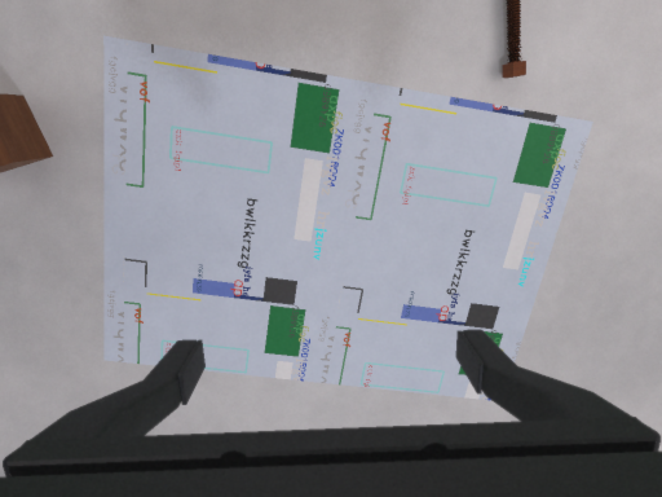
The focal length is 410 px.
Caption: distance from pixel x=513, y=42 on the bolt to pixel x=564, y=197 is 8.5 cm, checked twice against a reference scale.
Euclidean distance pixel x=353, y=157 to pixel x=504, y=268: 10.6 cm.
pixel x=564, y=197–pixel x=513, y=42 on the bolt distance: 8.5 cm.
